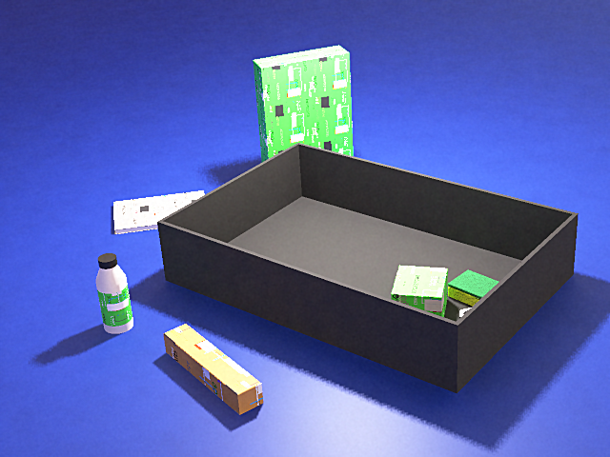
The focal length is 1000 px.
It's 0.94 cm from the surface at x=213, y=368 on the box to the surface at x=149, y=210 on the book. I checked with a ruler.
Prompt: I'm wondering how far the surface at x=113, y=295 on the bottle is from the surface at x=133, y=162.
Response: 71 cm

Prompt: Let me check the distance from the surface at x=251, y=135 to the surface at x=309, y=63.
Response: 45 cm

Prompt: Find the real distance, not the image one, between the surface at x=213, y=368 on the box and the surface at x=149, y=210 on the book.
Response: Roughly 62 cm. The 0.94 cm figure must have the wrong number or unit.

